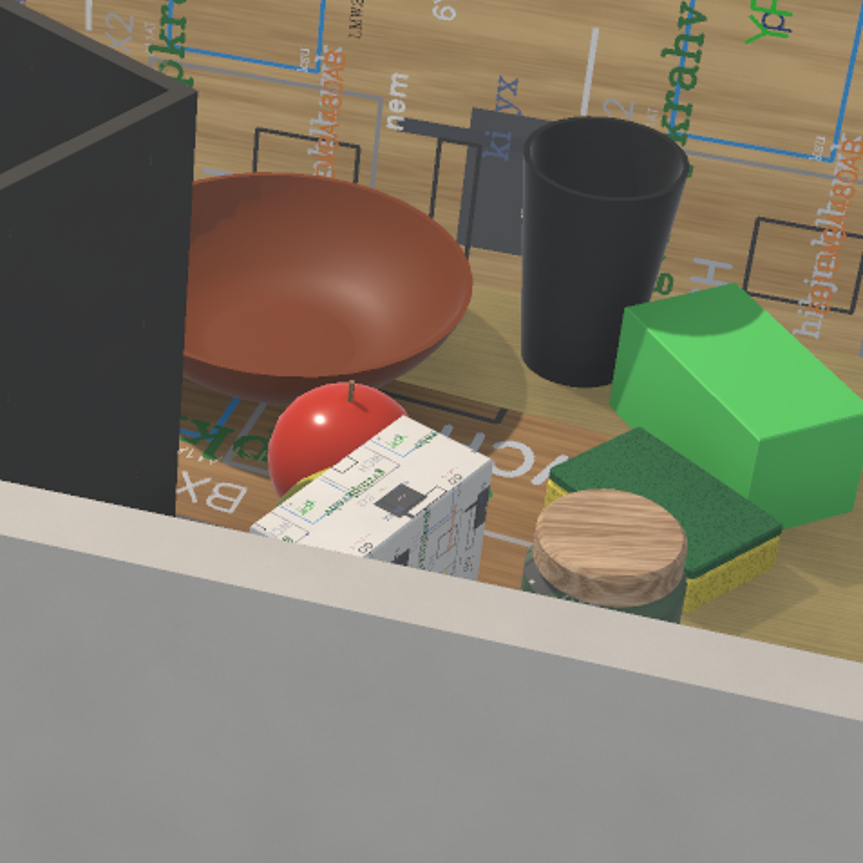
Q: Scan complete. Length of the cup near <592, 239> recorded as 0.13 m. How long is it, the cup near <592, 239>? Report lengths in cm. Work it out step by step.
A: Actual span ≈ 13.0 cm (given)
There's nothing to calculate: the length is 13.0 cm.
